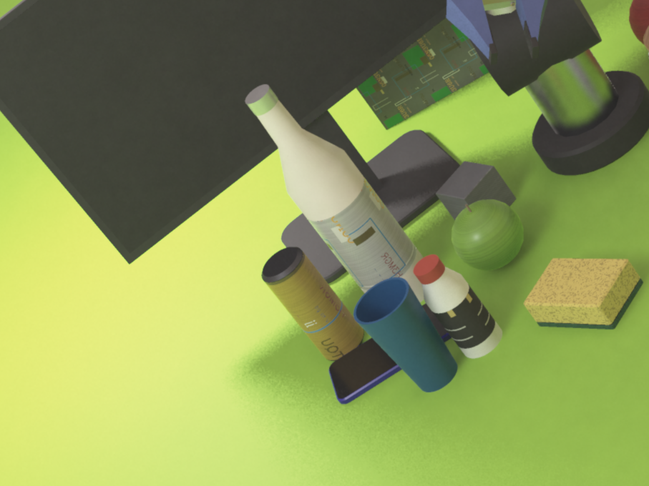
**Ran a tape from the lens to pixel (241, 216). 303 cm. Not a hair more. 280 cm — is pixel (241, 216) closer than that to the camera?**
no

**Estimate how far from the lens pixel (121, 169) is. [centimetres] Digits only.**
269

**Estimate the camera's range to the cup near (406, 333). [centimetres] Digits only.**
238

